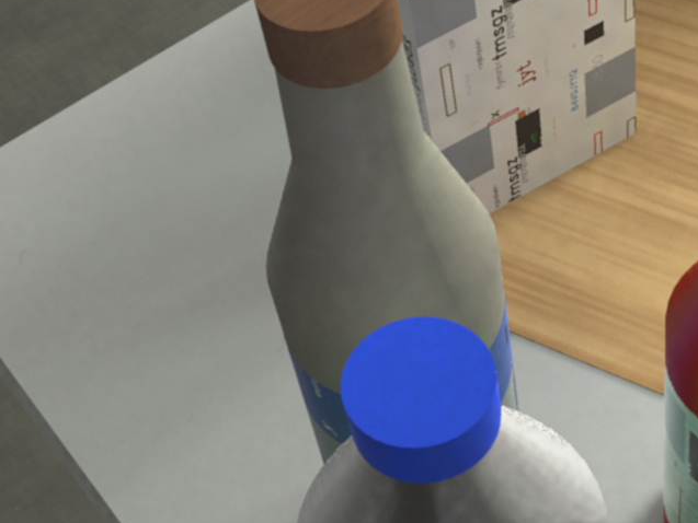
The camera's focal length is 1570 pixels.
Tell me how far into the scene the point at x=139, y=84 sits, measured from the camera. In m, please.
0.656 meters.
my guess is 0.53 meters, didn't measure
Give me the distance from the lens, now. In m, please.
0.656 meters.
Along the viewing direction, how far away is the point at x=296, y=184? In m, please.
0.372 meters.
